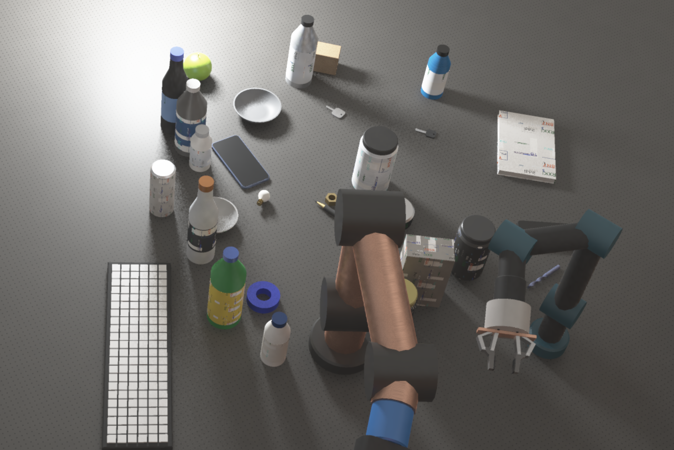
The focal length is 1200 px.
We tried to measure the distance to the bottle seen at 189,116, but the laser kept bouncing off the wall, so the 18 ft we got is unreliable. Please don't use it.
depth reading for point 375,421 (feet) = 6.8
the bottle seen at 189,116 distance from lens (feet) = 8.6
